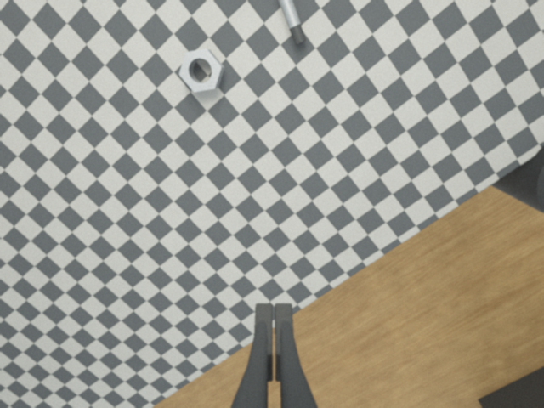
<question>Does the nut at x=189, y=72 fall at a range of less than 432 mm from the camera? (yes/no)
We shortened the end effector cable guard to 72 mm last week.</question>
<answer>Yes</answer>
